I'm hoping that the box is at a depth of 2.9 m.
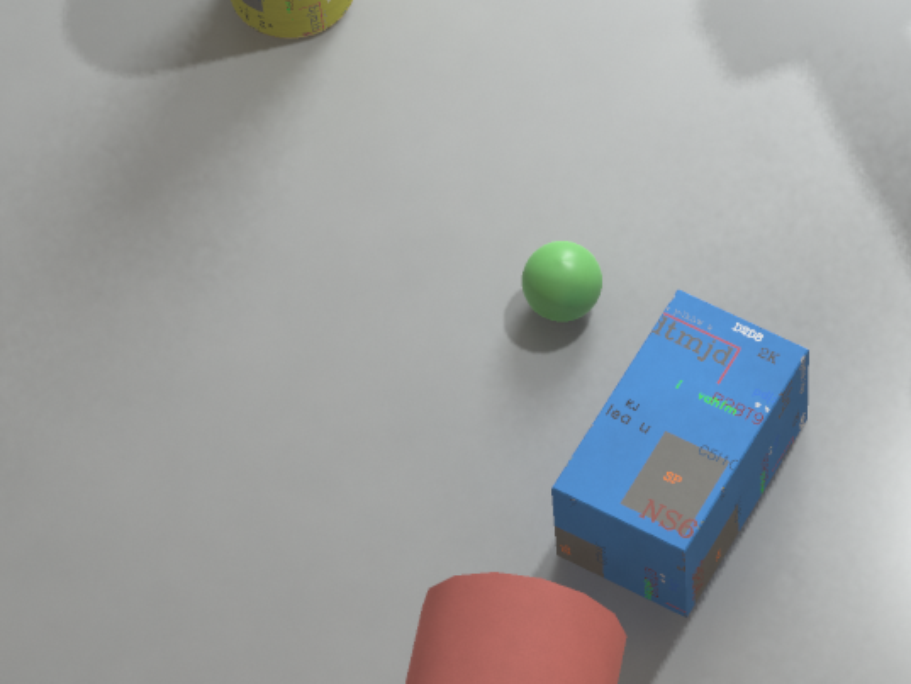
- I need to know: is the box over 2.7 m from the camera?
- no
